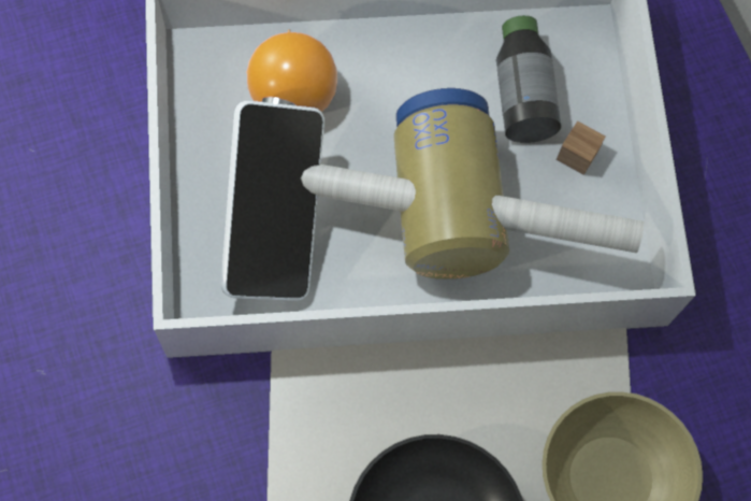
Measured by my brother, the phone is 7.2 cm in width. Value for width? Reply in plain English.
7.2 cm wide.
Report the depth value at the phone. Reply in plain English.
It's 91 cm away.
